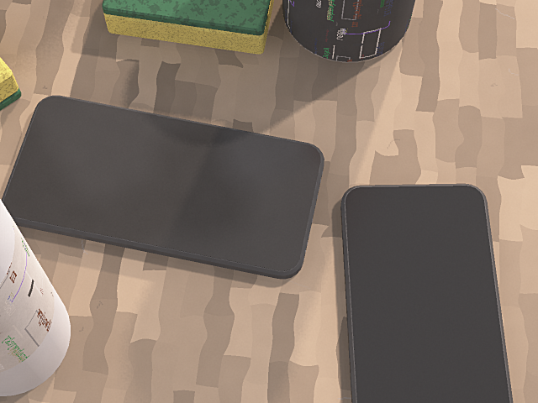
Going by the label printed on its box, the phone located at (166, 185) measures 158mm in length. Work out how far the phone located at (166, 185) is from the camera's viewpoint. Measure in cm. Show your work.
True size ≈ 15.8 cm (as stated)
Edge pixels: (18, 155), (313, 214)
Apparent size = √((313 - 18)² + (214 - 155)²) = 301 px
Focal length ≈ 940 px
Depth = focal length · true size / apparent size = 940 · 15.8 / 301 = 49.3 cm
